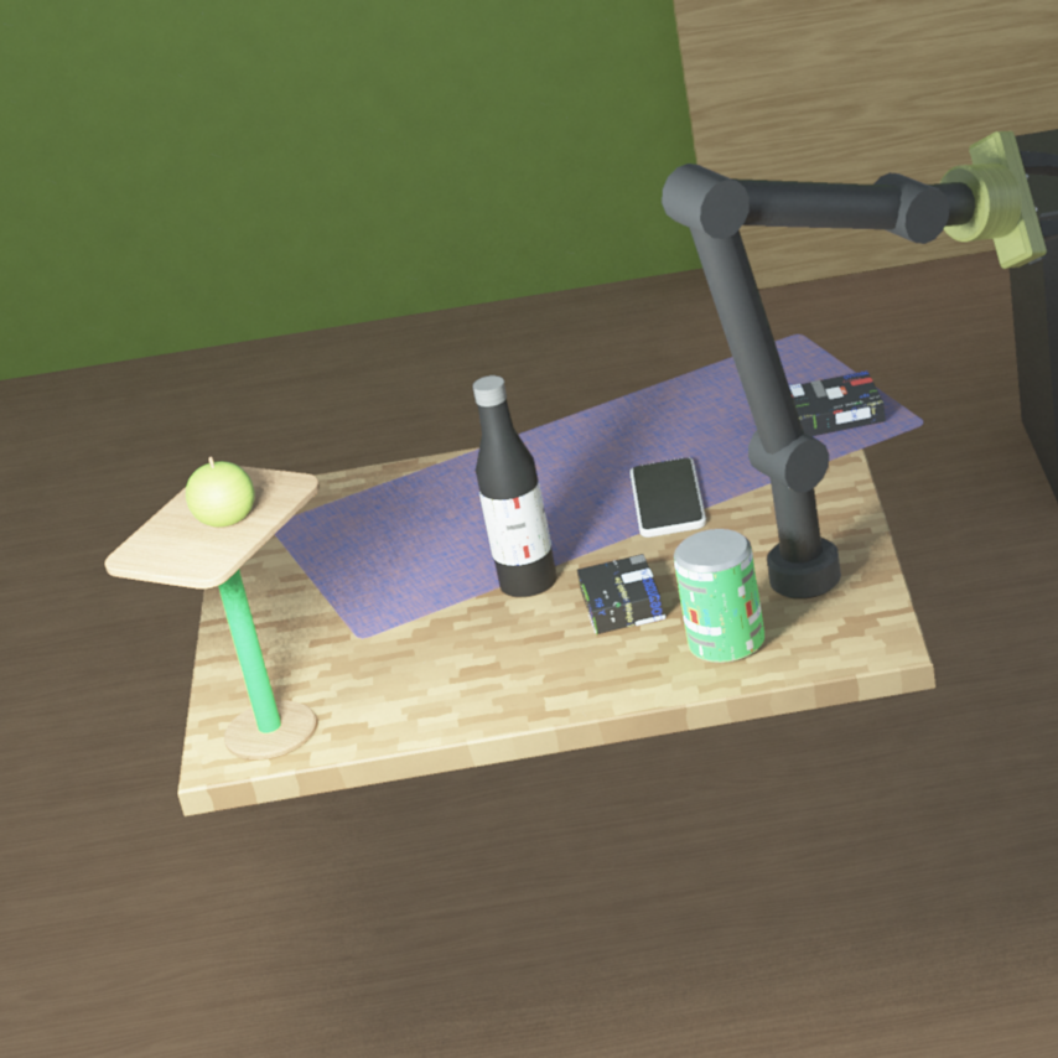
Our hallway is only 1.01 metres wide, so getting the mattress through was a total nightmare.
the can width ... 0.07 metres
